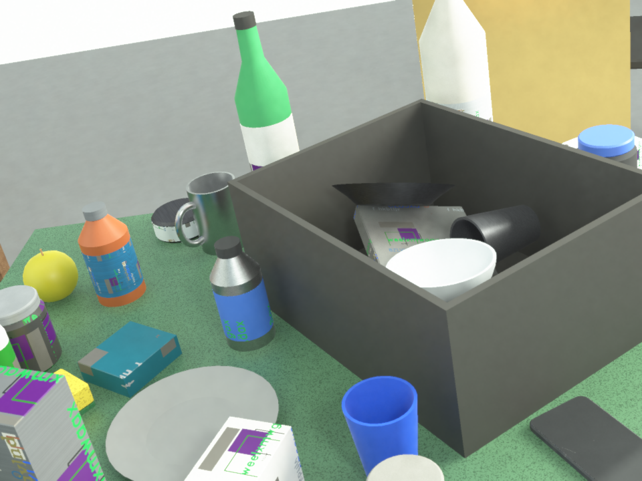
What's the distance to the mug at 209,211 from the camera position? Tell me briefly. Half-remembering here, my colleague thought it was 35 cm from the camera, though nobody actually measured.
Depth: 124.3 cm.
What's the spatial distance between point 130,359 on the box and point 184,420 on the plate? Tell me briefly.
About 11.9 cm apart.
